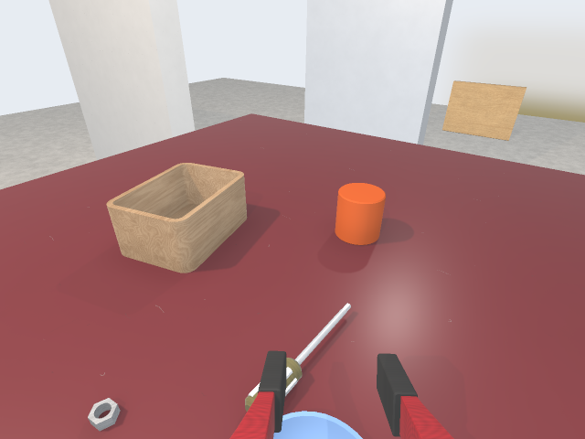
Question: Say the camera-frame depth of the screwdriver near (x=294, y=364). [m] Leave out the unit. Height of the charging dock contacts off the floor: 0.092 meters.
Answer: 0.254

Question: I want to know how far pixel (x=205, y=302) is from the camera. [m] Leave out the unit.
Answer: 0.335

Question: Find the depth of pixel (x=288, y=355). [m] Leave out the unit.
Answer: 0.283

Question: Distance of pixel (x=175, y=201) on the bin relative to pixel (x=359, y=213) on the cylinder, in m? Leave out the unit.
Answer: 0.255

